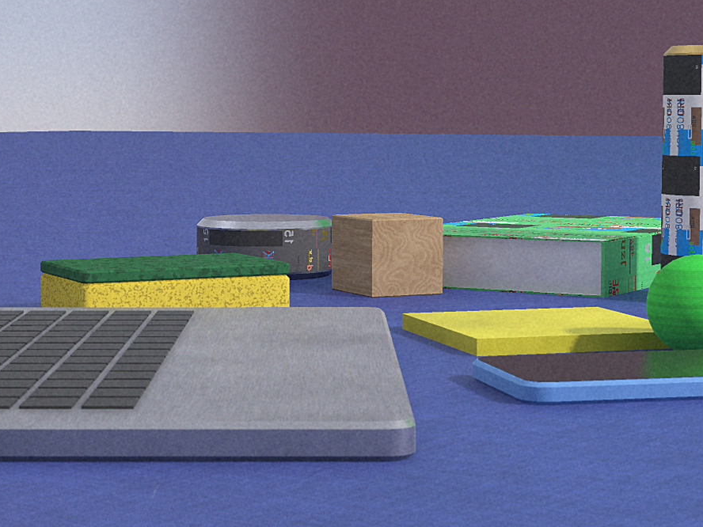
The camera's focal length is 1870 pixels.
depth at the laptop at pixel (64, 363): 66.3 centimetres.
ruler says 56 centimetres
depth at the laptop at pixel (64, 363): 56 centimetres.
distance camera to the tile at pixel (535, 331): 67.8 centimetres.
